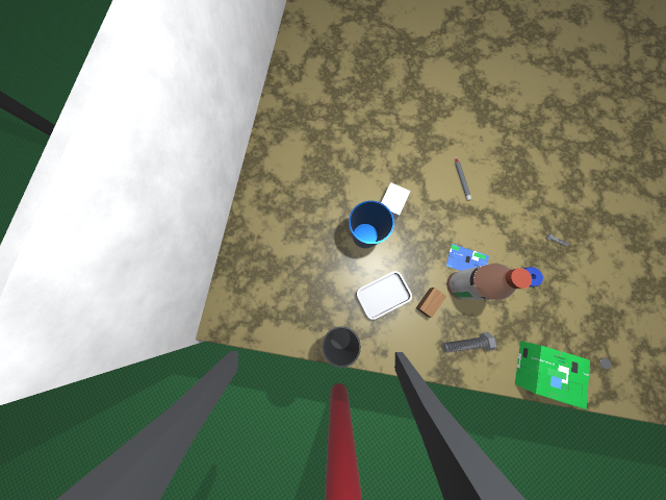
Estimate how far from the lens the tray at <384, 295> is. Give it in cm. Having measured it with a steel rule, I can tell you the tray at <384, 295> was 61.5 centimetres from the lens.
61.5 cm
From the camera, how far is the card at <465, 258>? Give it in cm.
63.5 cm
